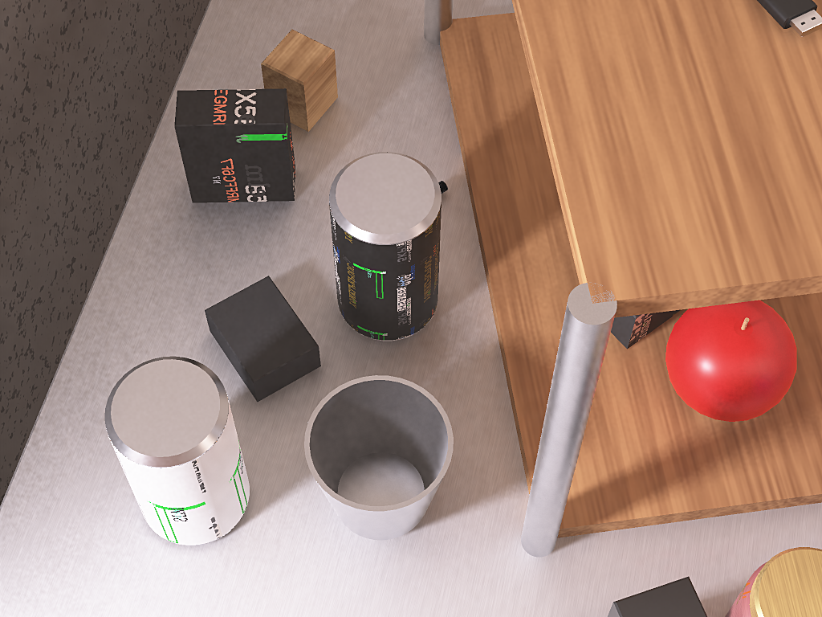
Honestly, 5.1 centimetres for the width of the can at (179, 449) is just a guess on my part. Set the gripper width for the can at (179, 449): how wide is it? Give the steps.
Distance from the camera ≈ 73.9 cm
Edge pixels: (124, 469), (236, 432)
Size in the image = √((236 − 124)² + (469 − 432)²) = 118 px
Focal length ≈ 1370 px
Actual size = distance from the camera × size in the image ÷ focal length = 73.9 × 118 ÷ 1370 = 6.4 cm
